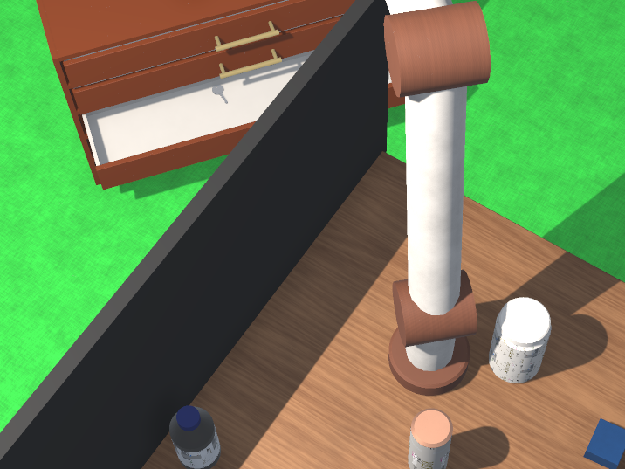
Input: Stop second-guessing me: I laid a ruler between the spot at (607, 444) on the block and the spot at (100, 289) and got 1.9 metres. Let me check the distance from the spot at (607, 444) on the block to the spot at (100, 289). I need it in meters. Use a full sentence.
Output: In the real scene, the spot at (607, 444) on the block and the spot at (100, 289) are separated by 1.9 metres, point to point.
